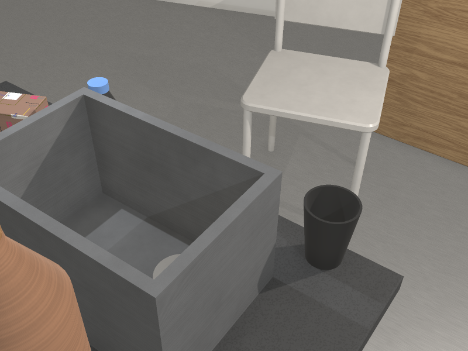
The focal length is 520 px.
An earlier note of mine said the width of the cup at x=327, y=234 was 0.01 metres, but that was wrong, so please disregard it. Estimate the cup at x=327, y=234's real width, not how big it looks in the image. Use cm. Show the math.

Distance ≈ 62.8 cm
Edges: (304, 227), (355, 227)
Apparent span = 355 − 304 = 51 px
Actual span = distance × apparent span ÷ focal length = 62.8 × 51 ÷ 520 = 6.2 cm
